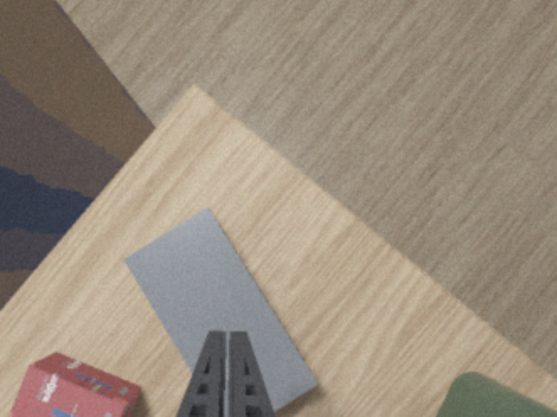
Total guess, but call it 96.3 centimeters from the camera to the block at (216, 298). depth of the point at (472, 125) 117.8 centimeters.
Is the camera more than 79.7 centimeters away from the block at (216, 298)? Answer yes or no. No.
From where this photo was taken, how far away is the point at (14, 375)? 26.8 centimeters.
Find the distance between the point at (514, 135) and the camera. 118.1 centimeters.
